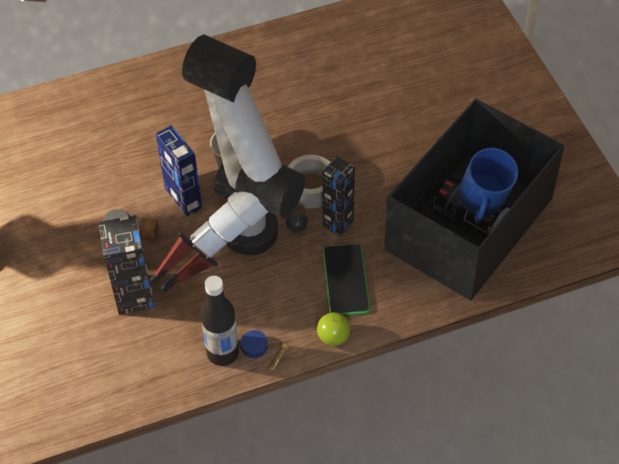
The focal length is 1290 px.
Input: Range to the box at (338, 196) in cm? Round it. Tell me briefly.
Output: Roughly 243 cm.
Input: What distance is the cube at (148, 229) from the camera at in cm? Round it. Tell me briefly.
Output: 251 cm or so.
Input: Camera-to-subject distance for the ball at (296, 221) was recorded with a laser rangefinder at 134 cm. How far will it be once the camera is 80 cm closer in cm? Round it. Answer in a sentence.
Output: That would be 54 cm.
